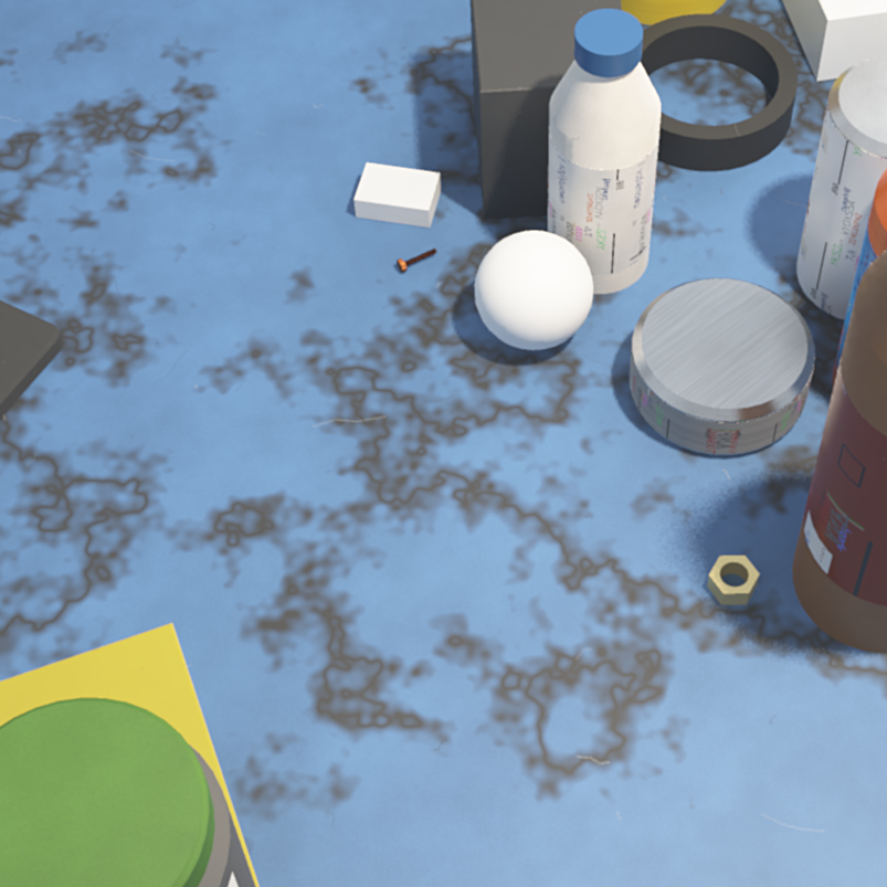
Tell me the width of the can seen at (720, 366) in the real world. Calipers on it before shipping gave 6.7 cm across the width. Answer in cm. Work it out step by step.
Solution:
Physical size = 6.7 cm (your figure)
There's nothing to calculate: the width is 6.7 cm.
